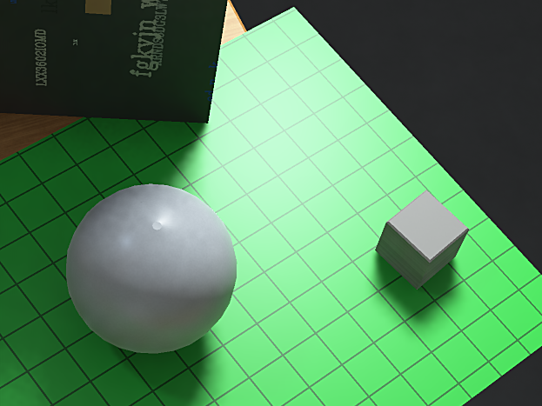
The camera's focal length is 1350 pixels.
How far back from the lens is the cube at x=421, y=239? 57.1 centimetres
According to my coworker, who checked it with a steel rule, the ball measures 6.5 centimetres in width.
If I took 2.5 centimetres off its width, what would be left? 4 centimetres
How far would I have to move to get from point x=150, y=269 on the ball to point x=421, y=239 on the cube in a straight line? 12.7 centimetres
